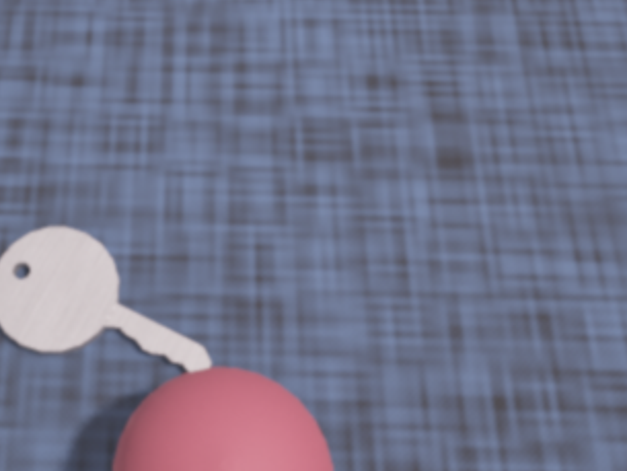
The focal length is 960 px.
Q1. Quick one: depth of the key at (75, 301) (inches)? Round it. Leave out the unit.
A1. 8

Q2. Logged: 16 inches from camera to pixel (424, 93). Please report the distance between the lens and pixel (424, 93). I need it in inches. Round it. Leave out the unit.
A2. 16

